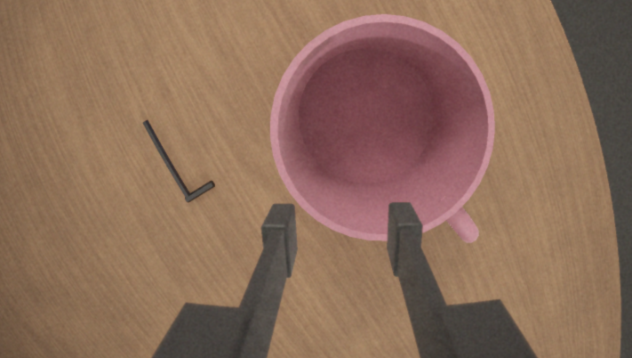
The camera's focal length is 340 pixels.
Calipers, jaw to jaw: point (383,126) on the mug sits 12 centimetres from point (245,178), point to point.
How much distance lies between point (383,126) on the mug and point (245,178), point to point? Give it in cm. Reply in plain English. The direct distance between point (383,126) on the mug and point (245,178) works out to 12 cm.
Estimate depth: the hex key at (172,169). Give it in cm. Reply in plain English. The hex key at (172,169) sits 27.9 cm from the camera.
